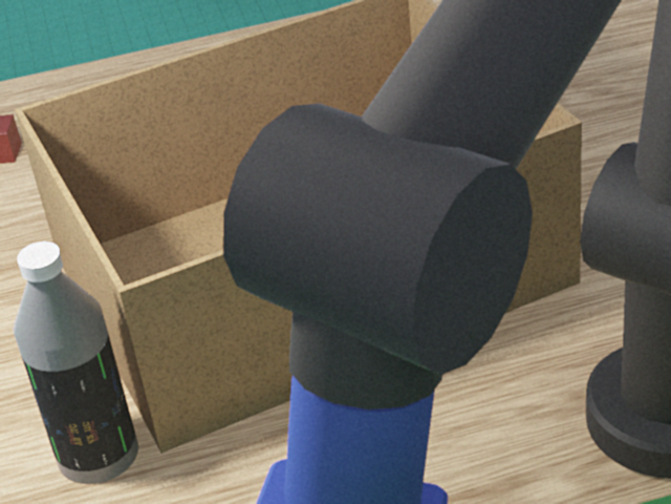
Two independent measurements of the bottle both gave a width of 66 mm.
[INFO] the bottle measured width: 66 mm
